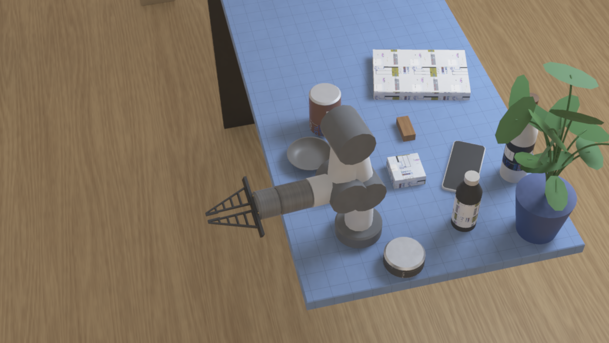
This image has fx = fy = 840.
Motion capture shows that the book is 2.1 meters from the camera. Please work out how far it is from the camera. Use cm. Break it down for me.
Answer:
Distance from the camera ≈ 210.0 cm (as stated)
So the depth is 210.0 cm.
